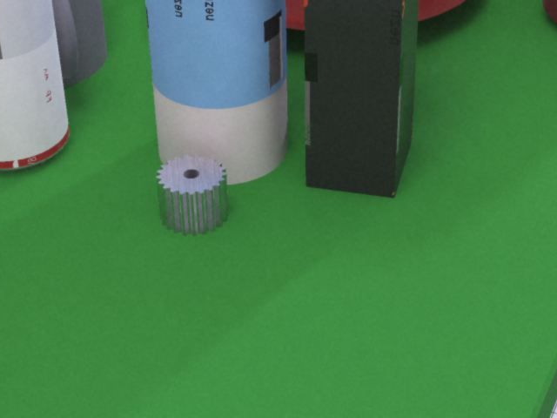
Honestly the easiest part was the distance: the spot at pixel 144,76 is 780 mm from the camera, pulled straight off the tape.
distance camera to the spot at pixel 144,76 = 780 mm
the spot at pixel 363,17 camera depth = 618 mm
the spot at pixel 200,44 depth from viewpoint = 640 mm
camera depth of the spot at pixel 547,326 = 595 mm
